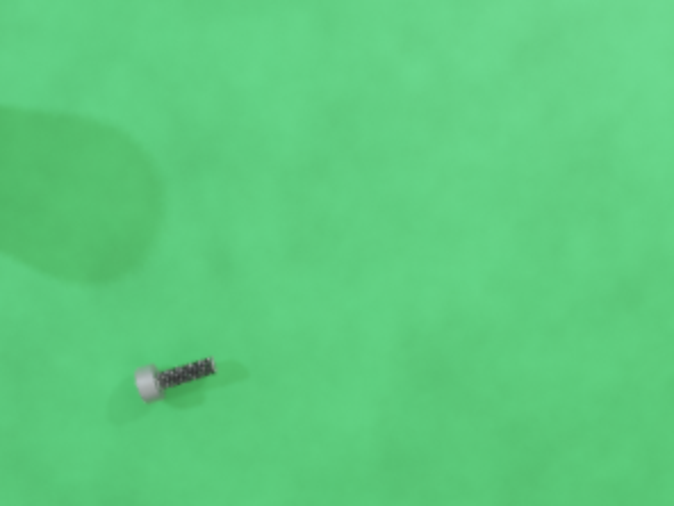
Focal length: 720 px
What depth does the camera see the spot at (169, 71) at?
About 16 in
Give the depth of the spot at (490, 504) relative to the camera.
About 17 in
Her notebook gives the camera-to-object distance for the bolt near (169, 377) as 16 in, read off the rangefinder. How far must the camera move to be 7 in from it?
9 in
